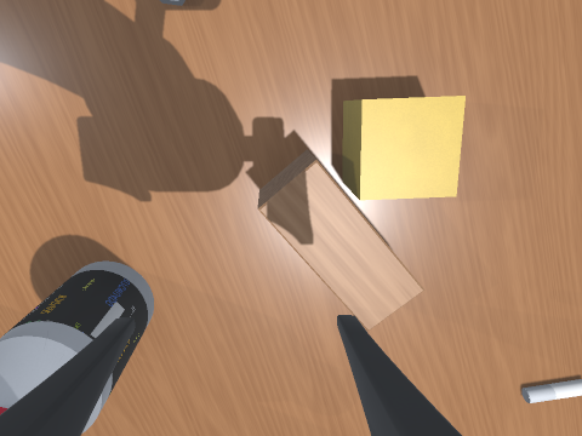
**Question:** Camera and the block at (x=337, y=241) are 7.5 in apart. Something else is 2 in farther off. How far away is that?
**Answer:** 9.5 in.

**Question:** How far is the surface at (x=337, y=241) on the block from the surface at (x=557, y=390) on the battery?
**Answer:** 7.8 in.

